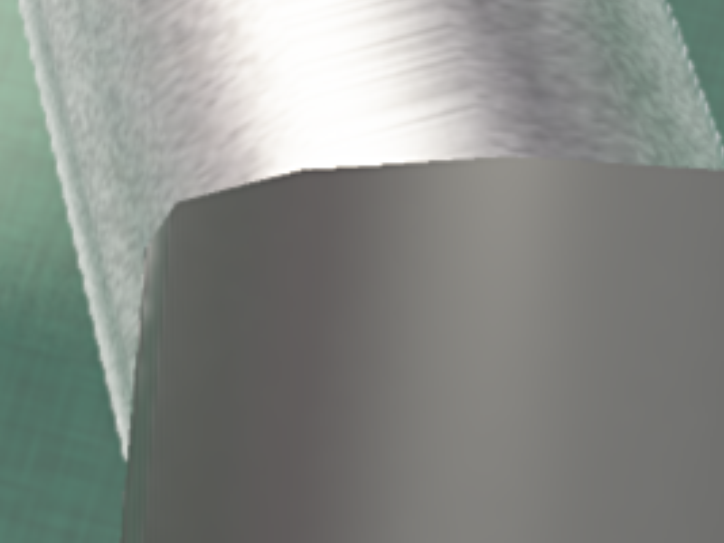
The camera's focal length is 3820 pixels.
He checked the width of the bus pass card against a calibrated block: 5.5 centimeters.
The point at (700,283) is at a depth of 26.6 centimeters.
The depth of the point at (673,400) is 26.4 centimeters.
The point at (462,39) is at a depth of 30.5 centimeters.
